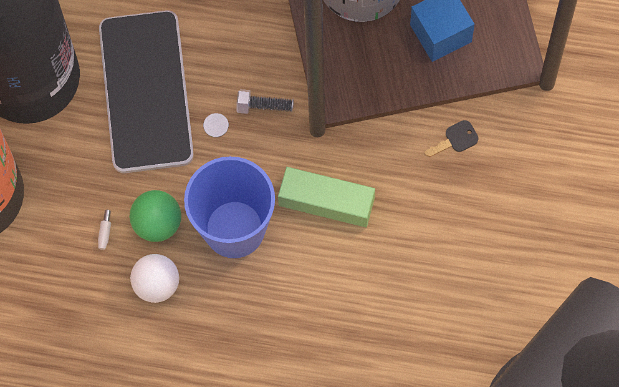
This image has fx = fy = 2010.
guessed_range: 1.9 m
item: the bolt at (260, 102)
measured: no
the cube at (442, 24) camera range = 1.68 m
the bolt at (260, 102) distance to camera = 1.7 m
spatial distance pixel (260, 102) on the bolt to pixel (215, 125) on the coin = 0.04 m
